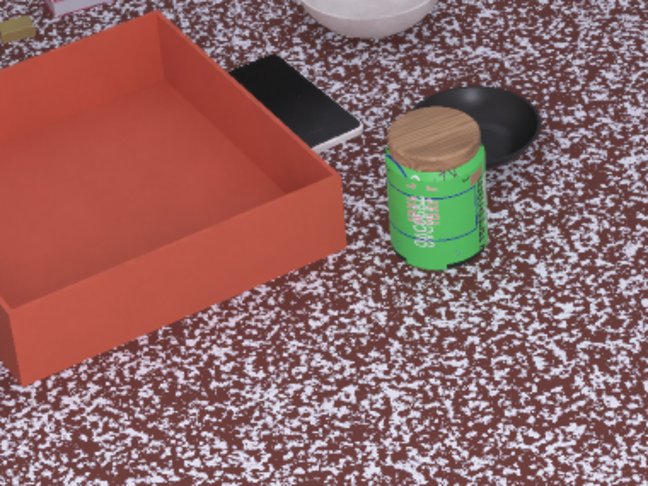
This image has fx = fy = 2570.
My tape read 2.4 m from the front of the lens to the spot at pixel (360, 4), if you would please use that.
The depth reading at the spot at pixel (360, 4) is 2.4 m.
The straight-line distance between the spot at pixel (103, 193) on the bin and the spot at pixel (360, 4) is 0.4 m.
